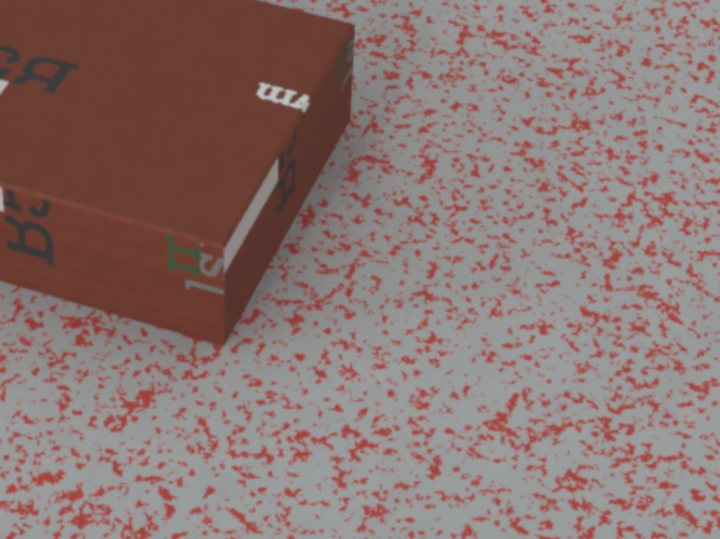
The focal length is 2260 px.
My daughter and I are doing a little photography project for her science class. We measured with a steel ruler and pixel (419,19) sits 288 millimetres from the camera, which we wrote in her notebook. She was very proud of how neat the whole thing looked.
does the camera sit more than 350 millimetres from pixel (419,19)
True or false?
false

